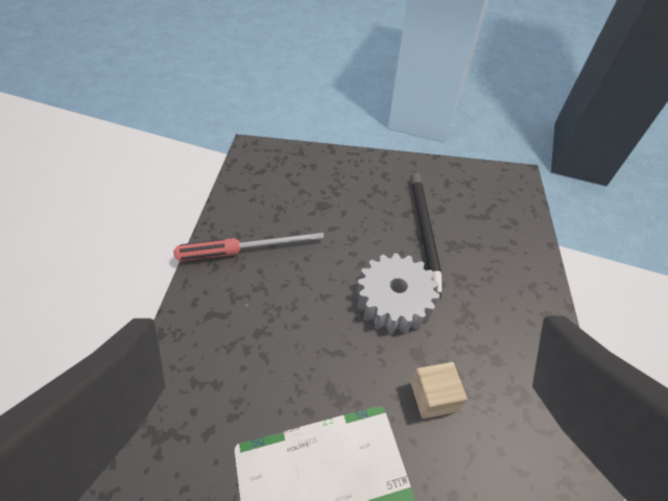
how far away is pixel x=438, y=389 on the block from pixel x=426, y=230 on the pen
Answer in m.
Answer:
0.129 m
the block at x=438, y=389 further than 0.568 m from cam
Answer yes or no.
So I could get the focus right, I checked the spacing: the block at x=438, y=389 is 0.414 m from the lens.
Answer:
No
